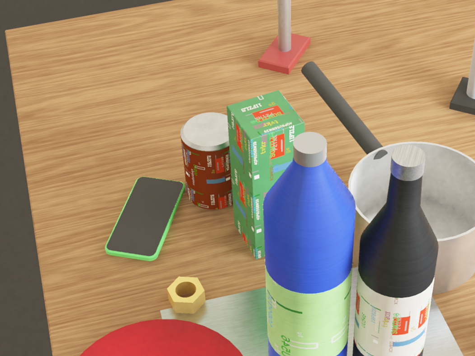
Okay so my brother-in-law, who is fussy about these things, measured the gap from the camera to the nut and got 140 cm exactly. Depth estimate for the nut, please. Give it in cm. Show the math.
Depth = 140.0 cm, as given
There's nothing to calculate: the depth is 140.0 cm.
